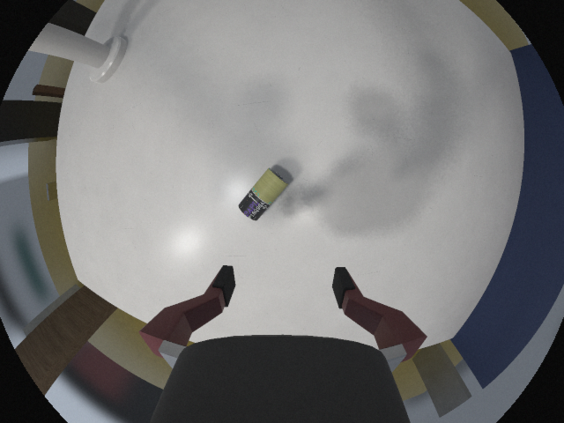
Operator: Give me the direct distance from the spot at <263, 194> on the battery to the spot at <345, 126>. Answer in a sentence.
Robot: The 3D distance between the spot at <263, 194> on the battery and the spot at <345, 126> comes to 11.6cm.
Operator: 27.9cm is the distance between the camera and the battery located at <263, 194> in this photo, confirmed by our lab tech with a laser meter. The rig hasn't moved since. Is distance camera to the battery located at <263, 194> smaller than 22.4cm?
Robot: no
